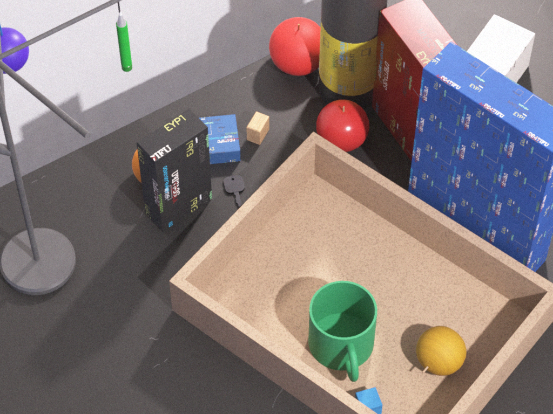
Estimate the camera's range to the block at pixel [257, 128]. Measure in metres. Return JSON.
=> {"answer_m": 2.26}
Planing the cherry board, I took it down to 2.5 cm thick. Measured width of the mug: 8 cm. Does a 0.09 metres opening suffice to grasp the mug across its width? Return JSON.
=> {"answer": true}
